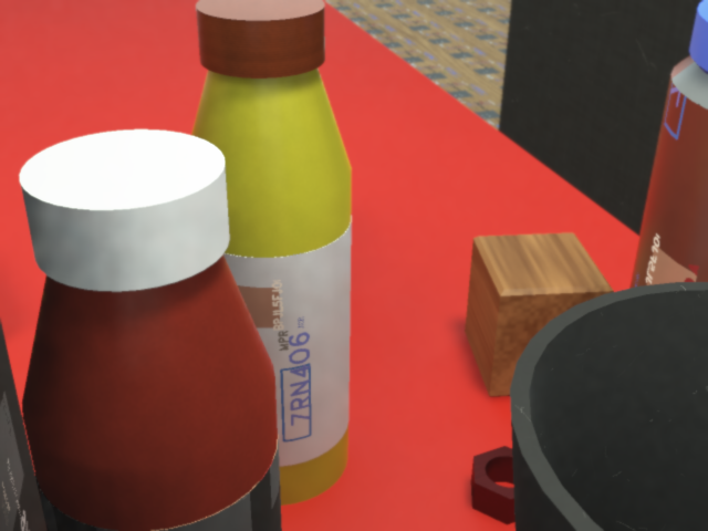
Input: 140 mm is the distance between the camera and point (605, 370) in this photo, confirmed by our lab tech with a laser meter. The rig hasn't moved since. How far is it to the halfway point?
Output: 70 mm
